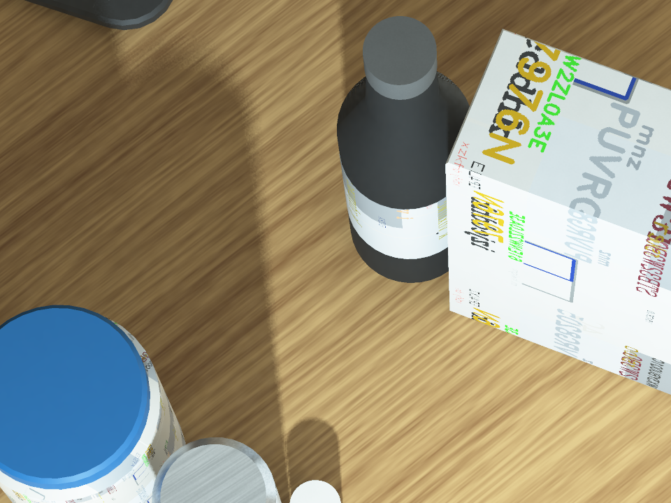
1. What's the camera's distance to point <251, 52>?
1343 mm
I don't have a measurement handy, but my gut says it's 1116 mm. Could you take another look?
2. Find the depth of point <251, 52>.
1343 mm
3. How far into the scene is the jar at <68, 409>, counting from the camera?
1146 mm
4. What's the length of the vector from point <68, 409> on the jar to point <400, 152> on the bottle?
178 mm
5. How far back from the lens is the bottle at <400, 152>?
1150 mm
